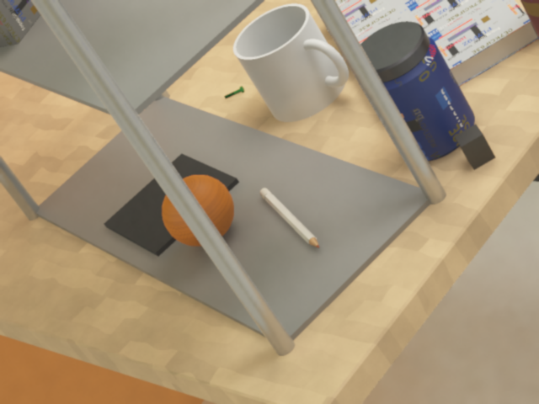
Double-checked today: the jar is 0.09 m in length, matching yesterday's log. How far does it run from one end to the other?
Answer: The true length of the jar, not its pixel size, is 0.09 m.
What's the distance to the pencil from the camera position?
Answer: The depth of the pencil is 1.12 m.
